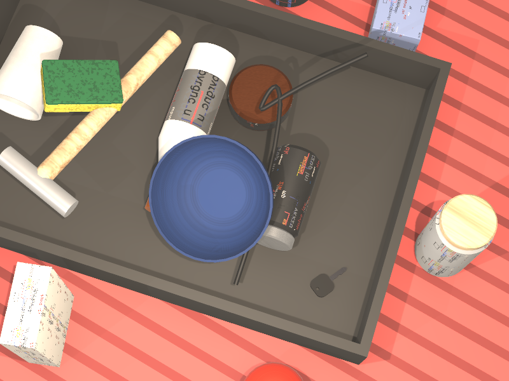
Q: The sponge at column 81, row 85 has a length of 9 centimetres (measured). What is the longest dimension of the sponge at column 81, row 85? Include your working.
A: Physical size ≈ 9.0 cm (as stated)
There's nothing to calculate: the length is 9.0 cm.
